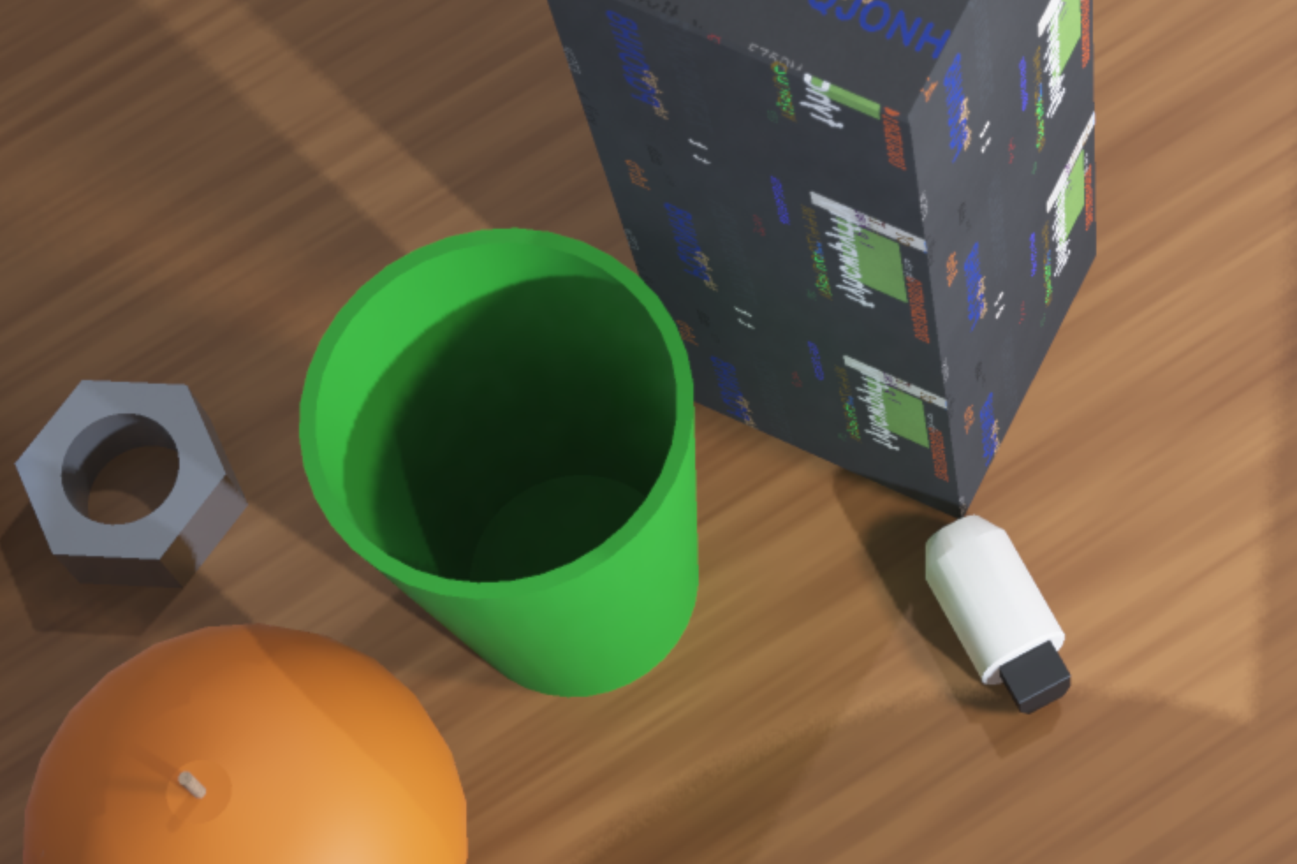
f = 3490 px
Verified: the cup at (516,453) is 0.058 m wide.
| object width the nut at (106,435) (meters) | 0.032 |
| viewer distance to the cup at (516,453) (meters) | 0.593 |
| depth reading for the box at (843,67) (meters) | 0.456 |
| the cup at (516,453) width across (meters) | 0.058 |
